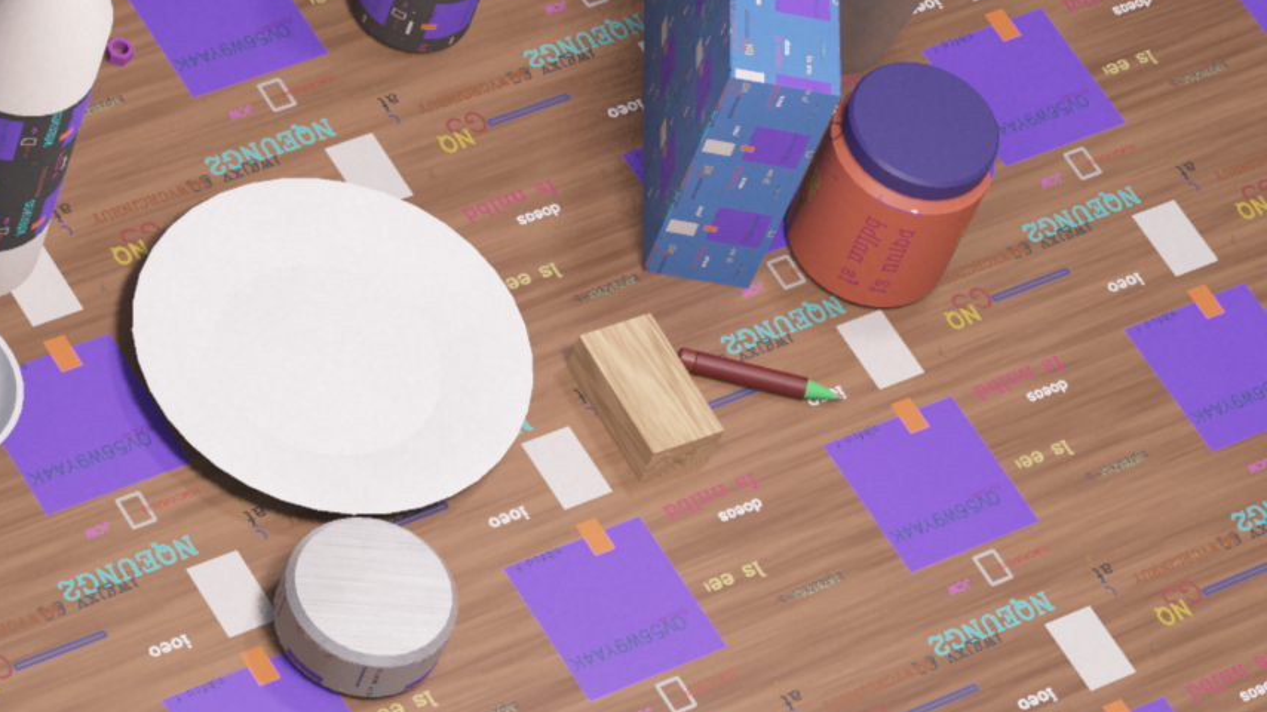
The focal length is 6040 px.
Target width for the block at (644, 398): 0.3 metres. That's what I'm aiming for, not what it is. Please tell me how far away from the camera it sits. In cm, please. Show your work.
Actual span: about 5.0 cm
Opposite edges: (602, 424), (686, 371)
Span in pixels = sqrt((686 - 602)^2 + (424 - 371)^2) = 99 px
Depth = focal length * actual span / span in pixels = 6040 * 5.0 / 99 = 305.1 cm
